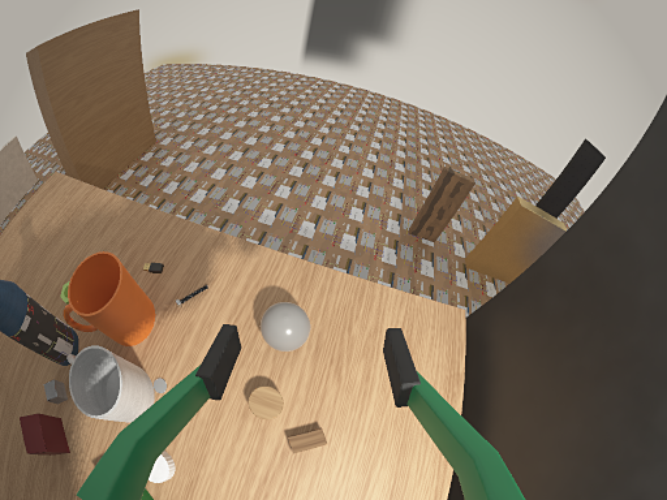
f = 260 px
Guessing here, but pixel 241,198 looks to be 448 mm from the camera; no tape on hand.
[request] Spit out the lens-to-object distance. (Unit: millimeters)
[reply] about 1738 mm
